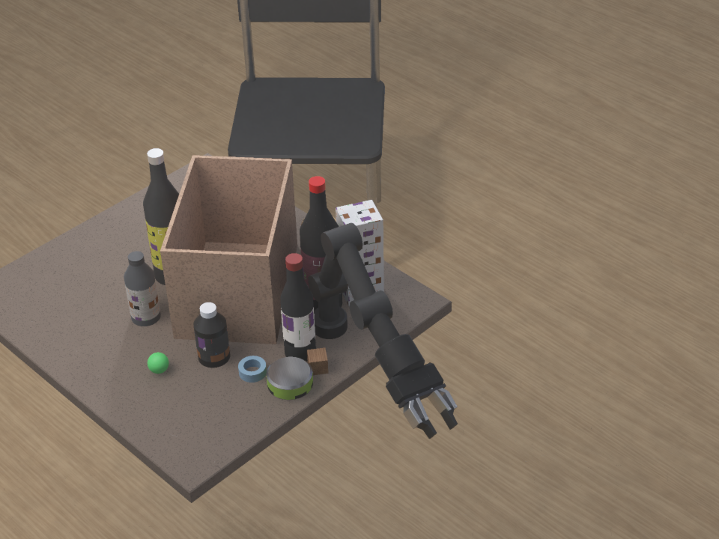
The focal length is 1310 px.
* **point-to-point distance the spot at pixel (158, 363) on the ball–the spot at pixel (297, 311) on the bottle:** 1 foot
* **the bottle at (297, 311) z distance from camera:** 8 feet
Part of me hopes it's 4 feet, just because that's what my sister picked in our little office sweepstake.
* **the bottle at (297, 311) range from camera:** 8 feet
